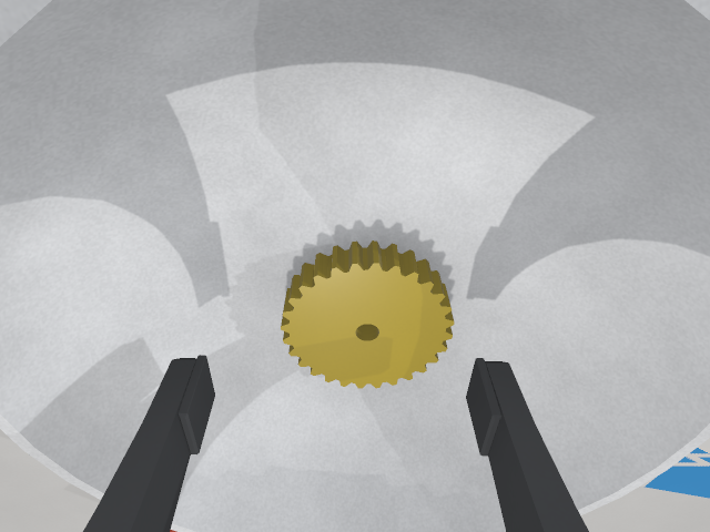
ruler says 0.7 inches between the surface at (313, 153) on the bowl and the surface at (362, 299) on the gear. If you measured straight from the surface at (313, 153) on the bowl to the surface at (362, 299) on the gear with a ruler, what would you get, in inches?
0.7 inches
